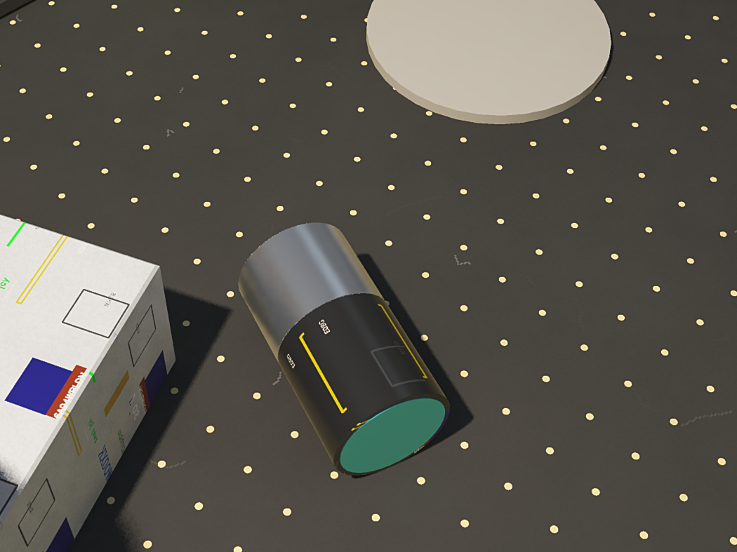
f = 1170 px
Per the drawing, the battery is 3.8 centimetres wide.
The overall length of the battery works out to 8.1 centimetres.
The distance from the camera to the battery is 34.4 centimetres.
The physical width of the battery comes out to 3.8 centimetres.
